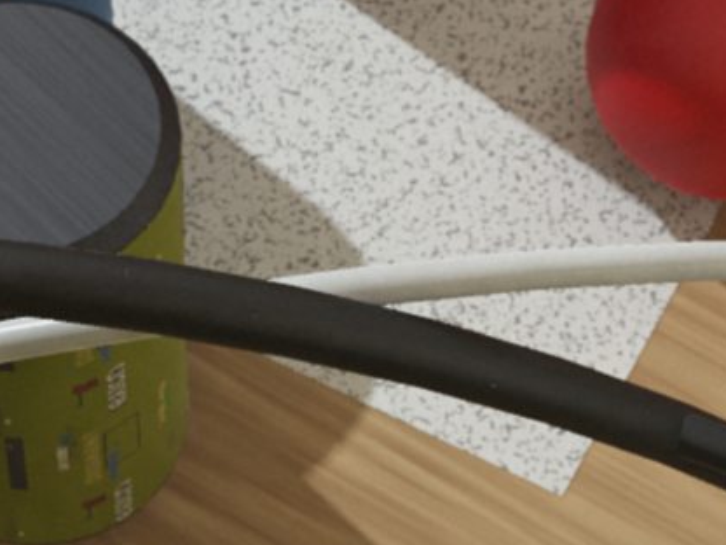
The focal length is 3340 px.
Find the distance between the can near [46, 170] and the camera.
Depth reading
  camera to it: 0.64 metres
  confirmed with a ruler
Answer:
0.64 metres
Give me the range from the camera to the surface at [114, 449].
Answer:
about 0.702 metres
